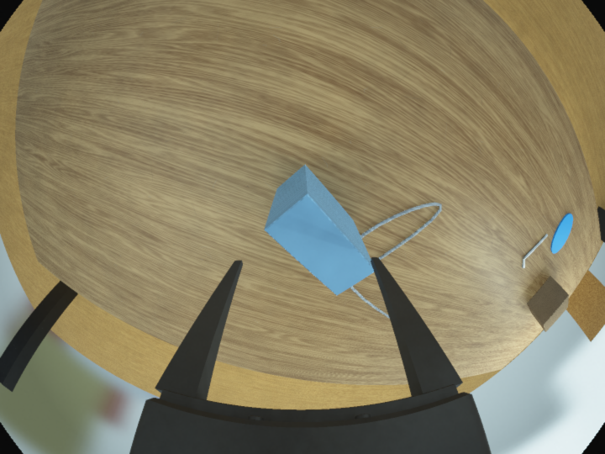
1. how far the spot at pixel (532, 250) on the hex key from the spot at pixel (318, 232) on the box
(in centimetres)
44.8 centimetres
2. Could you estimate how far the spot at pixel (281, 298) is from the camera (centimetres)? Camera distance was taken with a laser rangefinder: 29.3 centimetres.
29.3 centimetres
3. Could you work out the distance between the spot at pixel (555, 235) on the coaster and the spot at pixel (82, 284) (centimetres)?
101.3 centimetres
